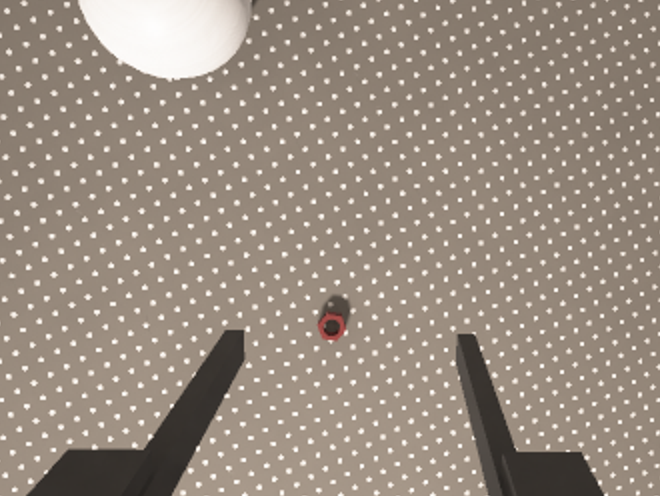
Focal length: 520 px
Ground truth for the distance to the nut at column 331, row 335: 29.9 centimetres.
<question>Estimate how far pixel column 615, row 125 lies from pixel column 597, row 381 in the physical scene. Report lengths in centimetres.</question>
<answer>15.4</answer>
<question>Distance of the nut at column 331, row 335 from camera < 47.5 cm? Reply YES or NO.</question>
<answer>YES</answer>
